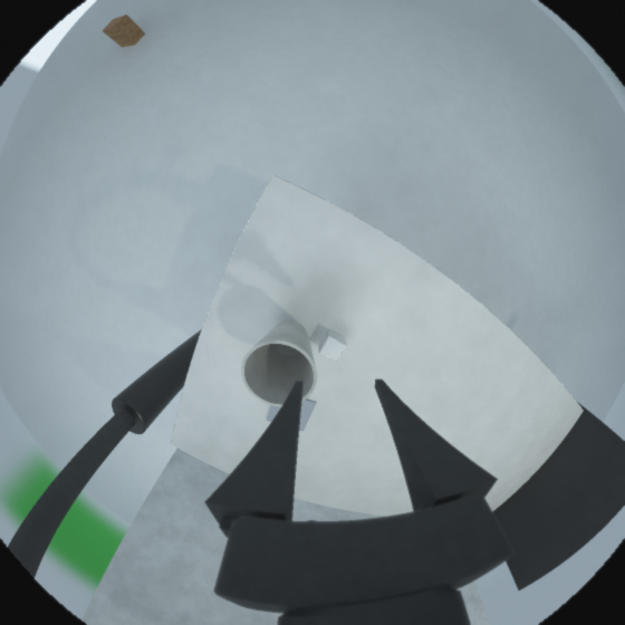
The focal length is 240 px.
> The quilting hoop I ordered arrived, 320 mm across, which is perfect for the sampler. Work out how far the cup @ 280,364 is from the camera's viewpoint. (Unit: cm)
About 28.2 centimetres
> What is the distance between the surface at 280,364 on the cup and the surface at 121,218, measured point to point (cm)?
About 119.1 centimetres
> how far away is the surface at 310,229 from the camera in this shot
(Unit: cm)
About 26.8 centimetres
